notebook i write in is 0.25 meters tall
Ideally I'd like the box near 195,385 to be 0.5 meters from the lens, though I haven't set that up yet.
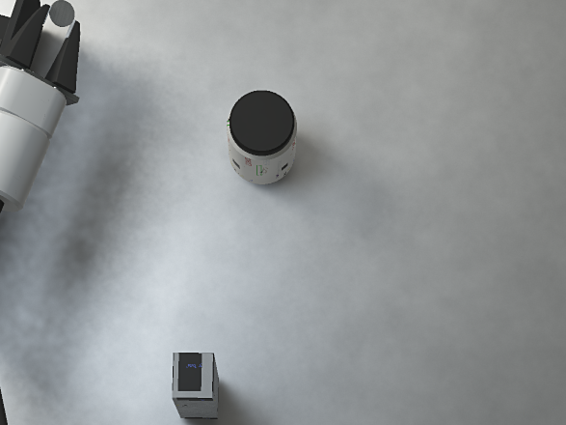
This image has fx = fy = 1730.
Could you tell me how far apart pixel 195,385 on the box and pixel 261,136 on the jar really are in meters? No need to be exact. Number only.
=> 0.3
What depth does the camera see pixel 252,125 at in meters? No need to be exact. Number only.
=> 1.7
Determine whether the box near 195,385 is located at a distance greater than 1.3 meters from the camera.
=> Yes.
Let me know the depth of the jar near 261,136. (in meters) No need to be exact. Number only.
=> 1.7
